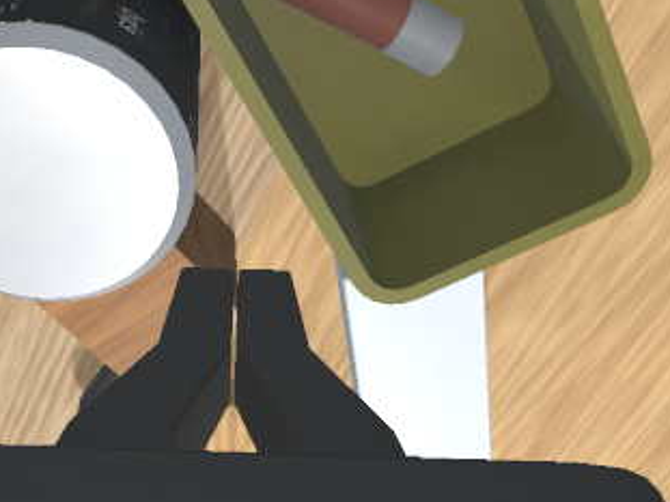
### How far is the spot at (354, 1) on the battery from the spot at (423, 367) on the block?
13.8 cm

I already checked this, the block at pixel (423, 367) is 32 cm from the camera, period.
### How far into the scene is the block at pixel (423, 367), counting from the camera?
32 cm

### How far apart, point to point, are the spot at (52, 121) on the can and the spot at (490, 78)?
17.3 cm

